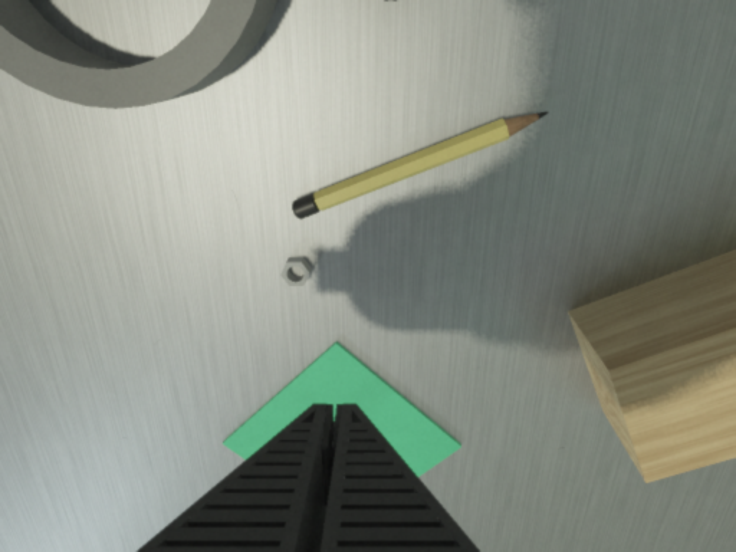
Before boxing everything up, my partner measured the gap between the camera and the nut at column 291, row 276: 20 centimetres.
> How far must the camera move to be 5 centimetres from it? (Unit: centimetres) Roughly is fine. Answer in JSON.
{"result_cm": 15}
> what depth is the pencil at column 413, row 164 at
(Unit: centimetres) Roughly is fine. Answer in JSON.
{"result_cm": 17}
